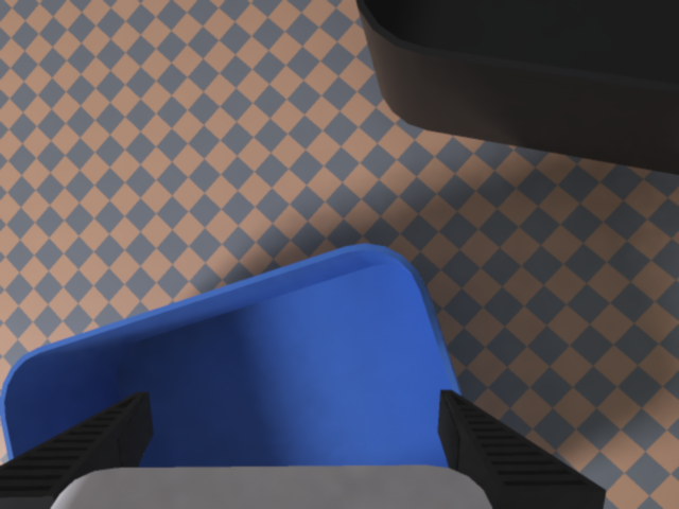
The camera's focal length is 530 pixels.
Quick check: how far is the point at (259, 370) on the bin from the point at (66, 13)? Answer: Somewhere around 22.6 cm.
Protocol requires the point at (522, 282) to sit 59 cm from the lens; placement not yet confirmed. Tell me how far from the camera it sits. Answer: That's 23.7 cm.
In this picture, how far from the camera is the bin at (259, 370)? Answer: That's 25.2 cm.
